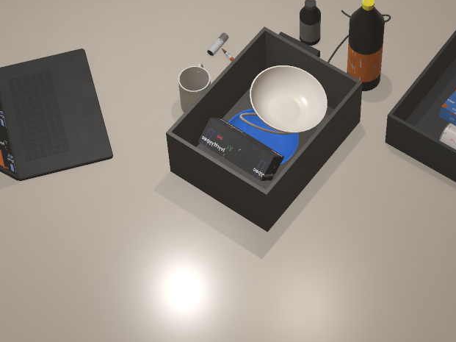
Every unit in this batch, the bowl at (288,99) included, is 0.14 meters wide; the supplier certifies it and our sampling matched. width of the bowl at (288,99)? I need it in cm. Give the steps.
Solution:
Real span = 14.0 cm (as stated)
So the width is 14.0 cm.
